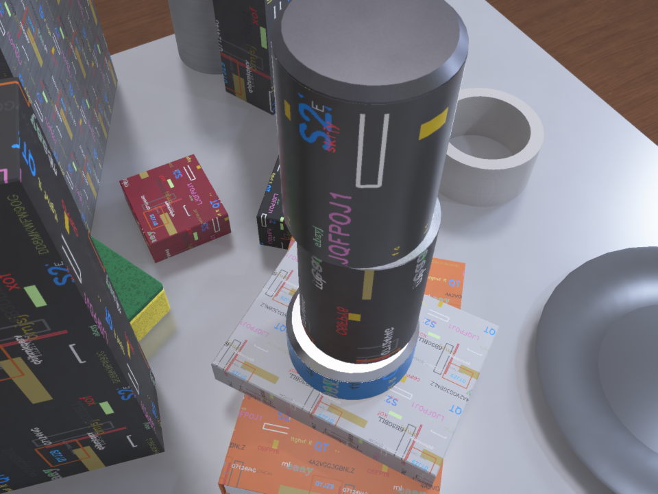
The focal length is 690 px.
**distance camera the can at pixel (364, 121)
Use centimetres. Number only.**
24.4

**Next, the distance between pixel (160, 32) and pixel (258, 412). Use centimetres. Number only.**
149.5

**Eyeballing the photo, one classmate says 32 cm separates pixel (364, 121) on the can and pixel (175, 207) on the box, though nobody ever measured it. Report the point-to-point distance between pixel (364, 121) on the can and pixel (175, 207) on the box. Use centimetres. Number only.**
34.6

